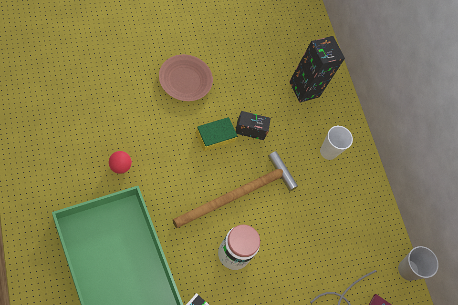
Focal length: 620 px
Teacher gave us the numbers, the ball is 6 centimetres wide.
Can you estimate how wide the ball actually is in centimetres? 6 centimetres
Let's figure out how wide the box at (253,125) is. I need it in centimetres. about 9 centimetres
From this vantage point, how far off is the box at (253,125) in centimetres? about 176 centimetres
